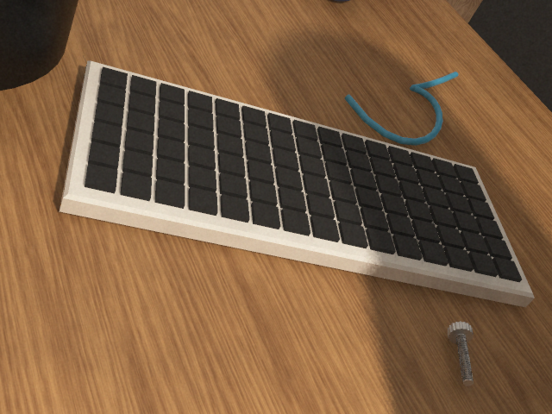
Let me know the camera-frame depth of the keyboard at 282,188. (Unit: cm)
~43.4 cm
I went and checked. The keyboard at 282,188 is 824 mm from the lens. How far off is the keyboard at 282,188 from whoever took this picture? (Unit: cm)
82.4 cm
